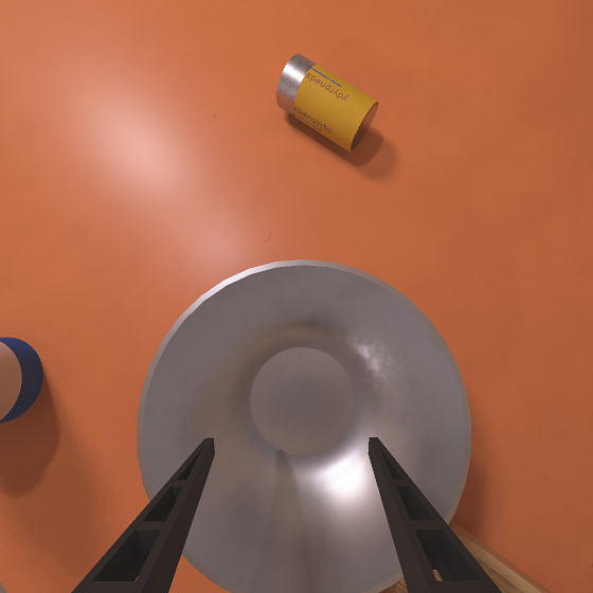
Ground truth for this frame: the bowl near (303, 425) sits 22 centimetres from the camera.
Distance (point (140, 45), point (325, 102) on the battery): 19.4 centimetres
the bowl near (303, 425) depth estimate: 22 centimetres
